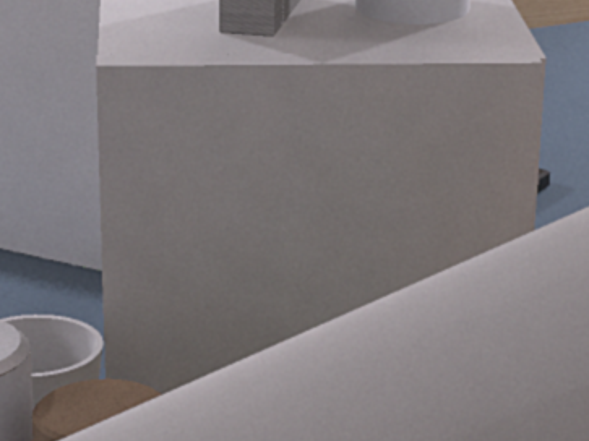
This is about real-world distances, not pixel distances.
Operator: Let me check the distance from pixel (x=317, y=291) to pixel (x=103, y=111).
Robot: 14.2 centimetres.
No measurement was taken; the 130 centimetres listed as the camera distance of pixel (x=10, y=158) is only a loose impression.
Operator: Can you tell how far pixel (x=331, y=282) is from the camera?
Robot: 101.4 centimetres.
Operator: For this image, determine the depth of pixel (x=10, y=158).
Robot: 126.7 centimetres.
